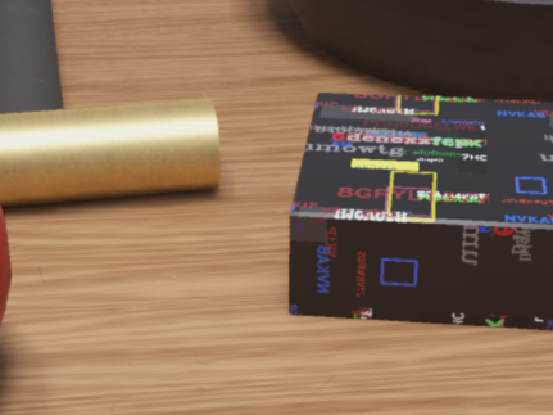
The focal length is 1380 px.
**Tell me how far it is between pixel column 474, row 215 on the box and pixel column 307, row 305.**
4.7 cm

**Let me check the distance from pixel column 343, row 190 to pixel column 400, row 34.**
Roughly 12.8 cm in a straight line.

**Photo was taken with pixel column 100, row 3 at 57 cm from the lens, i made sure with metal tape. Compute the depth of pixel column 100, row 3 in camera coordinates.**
The camera is 57 cm from pixel column 100, row 3.

